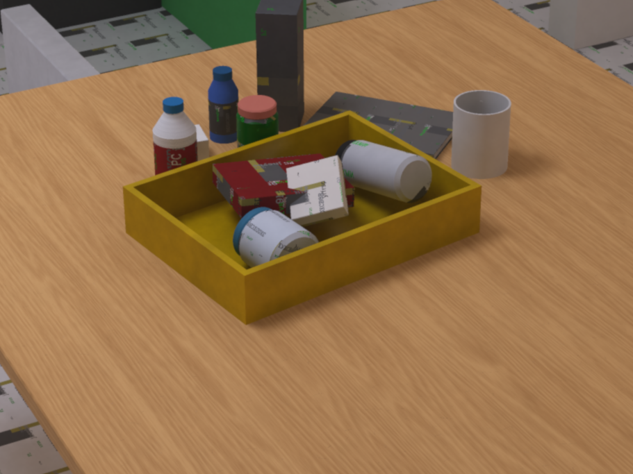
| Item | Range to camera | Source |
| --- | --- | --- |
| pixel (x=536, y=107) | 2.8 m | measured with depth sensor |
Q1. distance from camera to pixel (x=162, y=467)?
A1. approx. 1.99 m

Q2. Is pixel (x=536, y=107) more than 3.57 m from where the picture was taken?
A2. nope

